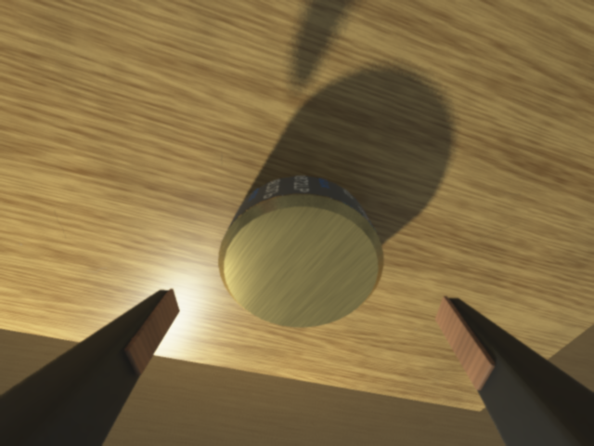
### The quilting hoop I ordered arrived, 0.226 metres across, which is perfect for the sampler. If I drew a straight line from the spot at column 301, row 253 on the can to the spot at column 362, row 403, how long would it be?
approx. 2.14 metres

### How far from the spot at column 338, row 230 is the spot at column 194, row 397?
approx. 2.161 metres

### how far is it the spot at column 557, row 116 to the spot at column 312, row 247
approx. 0.136 metres

